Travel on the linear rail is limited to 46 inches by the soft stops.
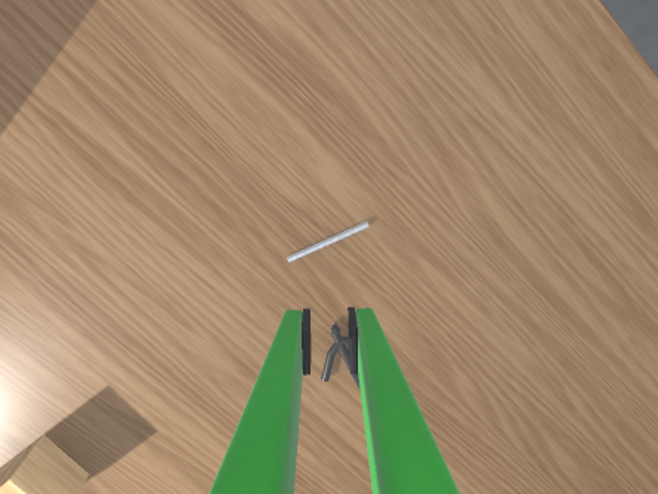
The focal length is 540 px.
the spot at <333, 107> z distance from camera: 12.4 inches
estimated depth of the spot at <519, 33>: 11.9 inches
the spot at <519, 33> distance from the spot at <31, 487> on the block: 15.9 inches
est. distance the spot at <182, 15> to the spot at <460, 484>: 14.4 inches
